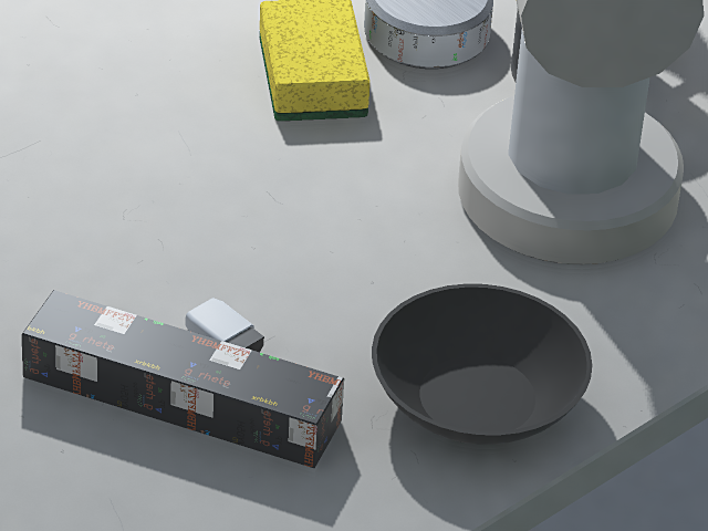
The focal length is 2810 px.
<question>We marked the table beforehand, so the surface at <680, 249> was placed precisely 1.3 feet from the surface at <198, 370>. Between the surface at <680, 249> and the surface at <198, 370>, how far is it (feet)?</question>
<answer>1.3 feet.</answer>
